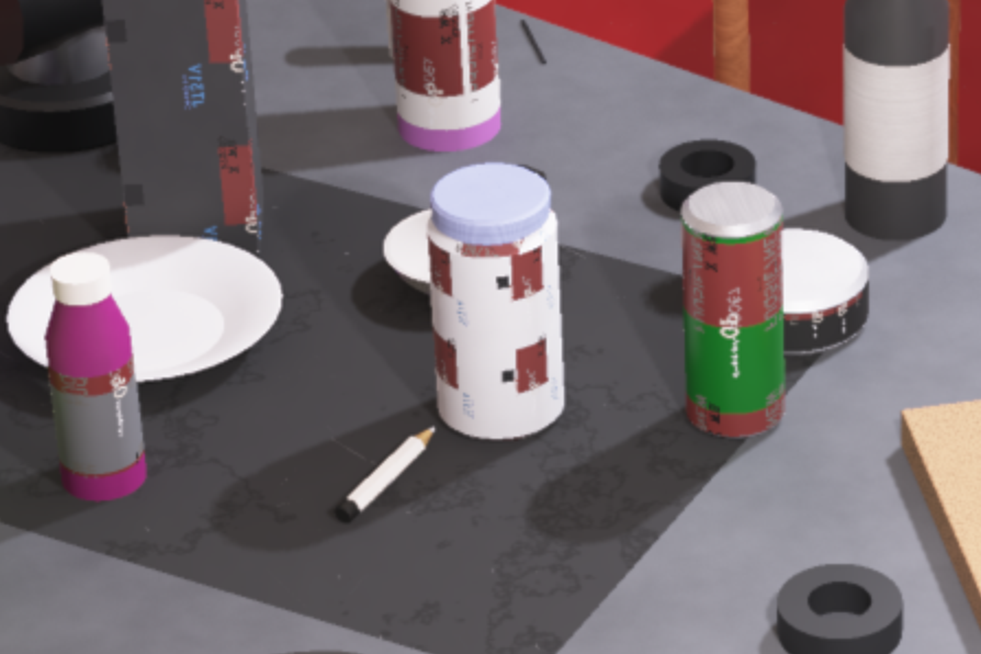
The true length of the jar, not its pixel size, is 15 cm.
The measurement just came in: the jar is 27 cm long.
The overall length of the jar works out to 27 cm.
